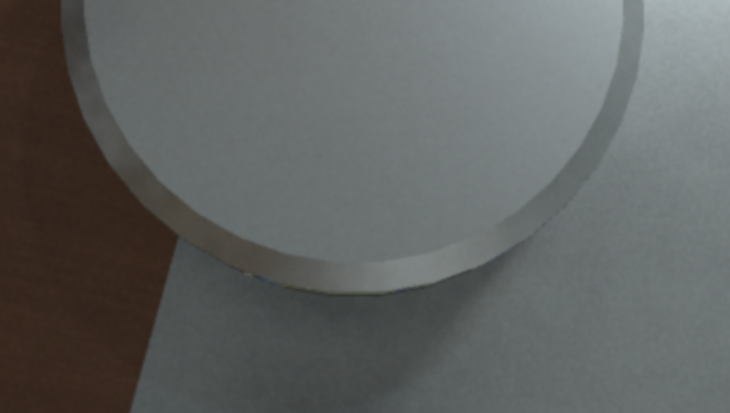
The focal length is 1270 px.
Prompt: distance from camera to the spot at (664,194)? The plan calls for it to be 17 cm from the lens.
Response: approx. 21.4 cm

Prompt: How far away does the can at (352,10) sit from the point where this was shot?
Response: approx. 18 cm

